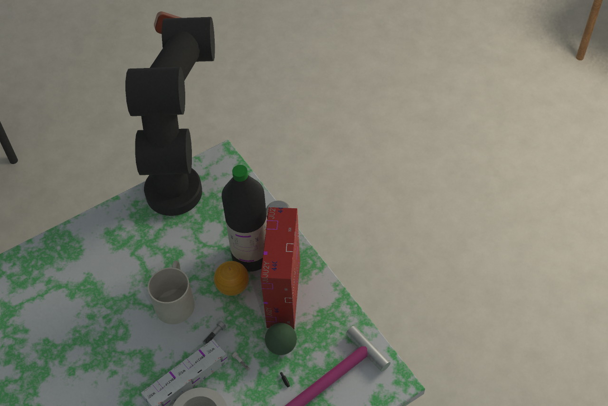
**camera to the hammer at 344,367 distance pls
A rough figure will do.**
Close to 1.8 metres.

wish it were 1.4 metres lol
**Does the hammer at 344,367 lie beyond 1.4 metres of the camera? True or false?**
true

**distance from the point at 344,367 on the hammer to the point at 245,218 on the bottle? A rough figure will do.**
My estimate is 0.4 metres.

